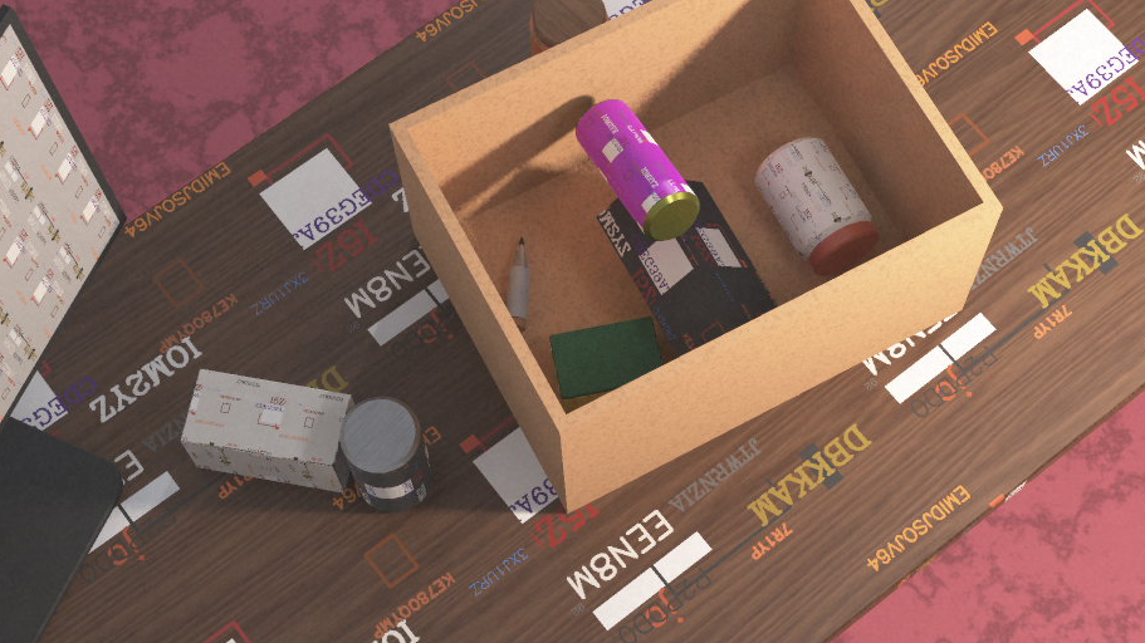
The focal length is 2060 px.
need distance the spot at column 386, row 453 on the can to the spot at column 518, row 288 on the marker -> around 0.23 meters
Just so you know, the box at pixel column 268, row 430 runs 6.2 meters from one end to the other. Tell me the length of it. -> That 6.2 meters doesn't fit this picture. I'd estimate 0.13 meters.
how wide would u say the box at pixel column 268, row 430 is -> around 0.08 meters
